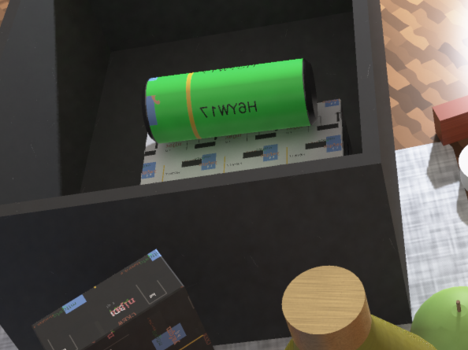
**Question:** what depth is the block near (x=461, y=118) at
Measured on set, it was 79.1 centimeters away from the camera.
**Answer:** 79.1 centimeters

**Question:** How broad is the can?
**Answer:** 5.2 centimeters

